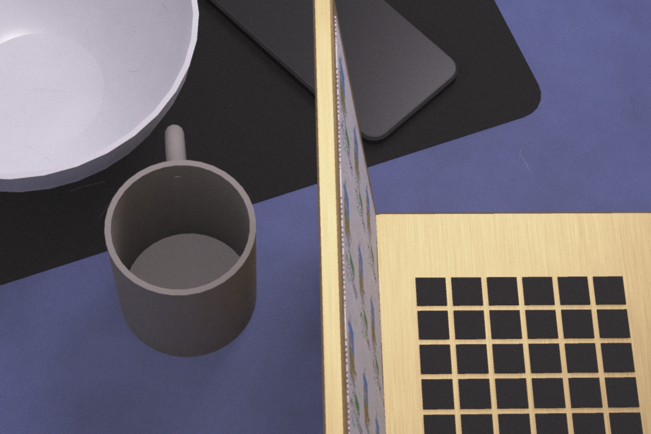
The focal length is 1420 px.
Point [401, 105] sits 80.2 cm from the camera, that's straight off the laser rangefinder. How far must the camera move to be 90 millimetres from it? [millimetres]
712
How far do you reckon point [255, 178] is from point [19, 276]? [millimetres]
139
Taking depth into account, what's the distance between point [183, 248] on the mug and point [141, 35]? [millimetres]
130
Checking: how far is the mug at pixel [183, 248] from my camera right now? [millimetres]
761
